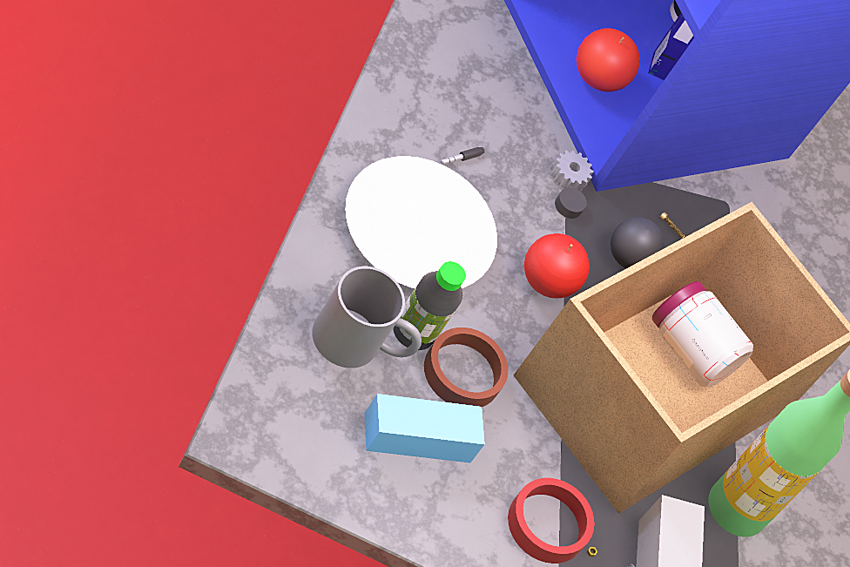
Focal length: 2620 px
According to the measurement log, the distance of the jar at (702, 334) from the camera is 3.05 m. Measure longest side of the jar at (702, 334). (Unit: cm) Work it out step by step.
Distance from the camera ≈ 305.0 cm (as stated)
Edge pixels: (671, 295), (732, 372)
Apparent size = √((732 − 671)² + (372 − 295)²) = 98 px
Actual size = distance from the camera × apparent size ÷ focal length = 305.0 × 98 ÷ 2620 = 11.4 cm
